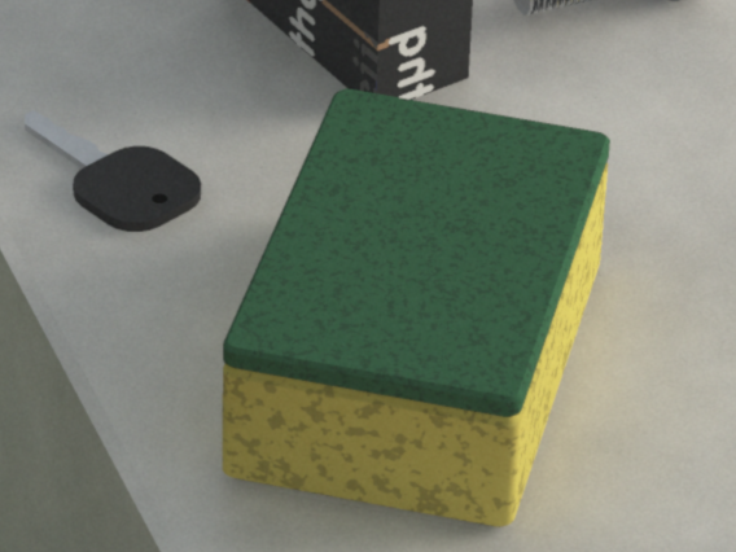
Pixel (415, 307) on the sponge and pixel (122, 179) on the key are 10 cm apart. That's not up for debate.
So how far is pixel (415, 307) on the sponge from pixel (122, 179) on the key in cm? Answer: 10 cm.
